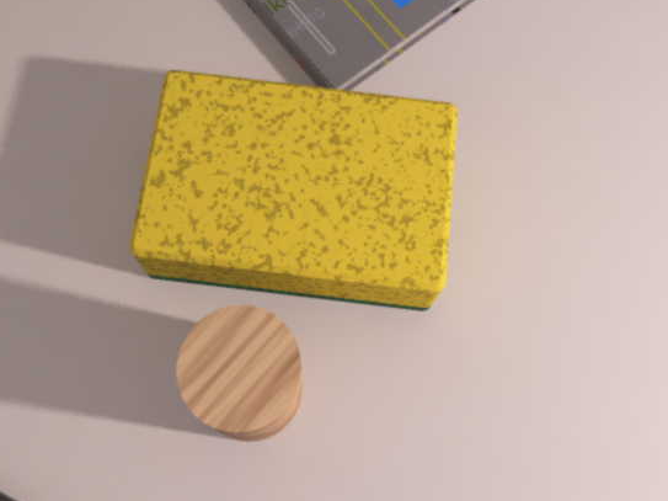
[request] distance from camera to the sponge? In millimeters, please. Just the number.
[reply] 303
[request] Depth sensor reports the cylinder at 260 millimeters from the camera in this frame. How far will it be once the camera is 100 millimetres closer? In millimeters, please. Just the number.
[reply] 160
